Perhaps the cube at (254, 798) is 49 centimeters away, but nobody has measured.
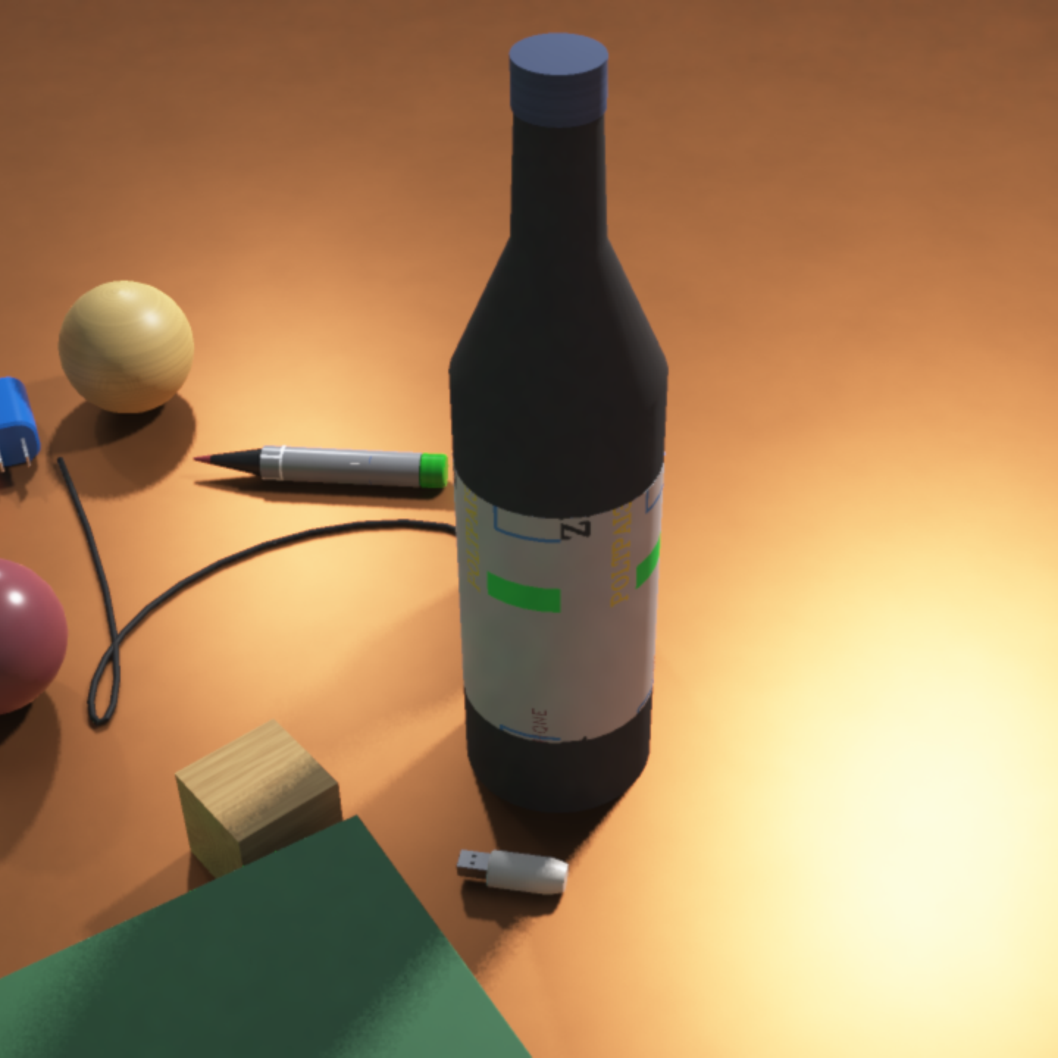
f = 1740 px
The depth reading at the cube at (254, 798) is 63.7 centimeters.
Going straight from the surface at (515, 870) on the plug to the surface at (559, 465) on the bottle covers 16.7 centimeters.
